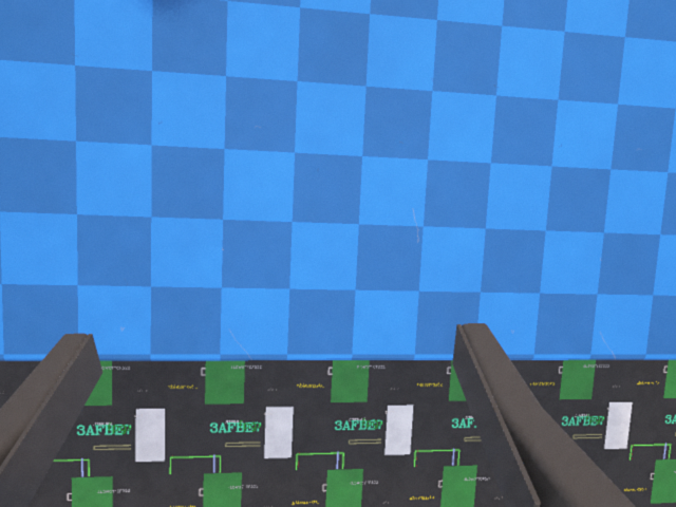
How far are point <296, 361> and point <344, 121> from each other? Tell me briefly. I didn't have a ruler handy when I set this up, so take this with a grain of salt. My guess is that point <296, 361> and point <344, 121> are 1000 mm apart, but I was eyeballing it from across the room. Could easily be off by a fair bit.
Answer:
About 784 mm.
